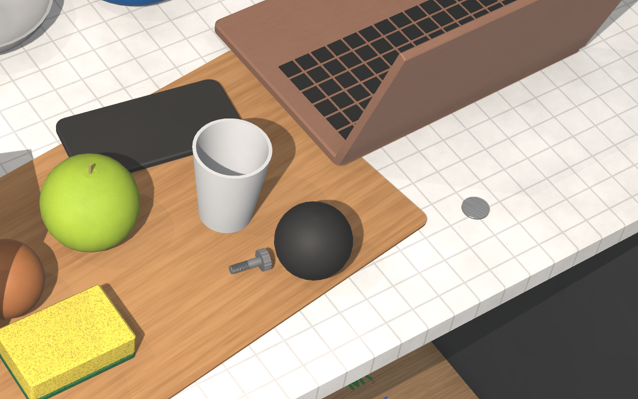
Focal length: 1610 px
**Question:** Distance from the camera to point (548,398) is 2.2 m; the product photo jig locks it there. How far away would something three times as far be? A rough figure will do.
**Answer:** 6.6 m

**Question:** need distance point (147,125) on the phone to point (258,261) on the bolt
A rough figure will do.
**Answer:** 0.2 m

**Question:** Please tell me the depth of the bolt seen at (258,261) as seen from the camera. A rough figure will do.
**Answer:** 1.3 m

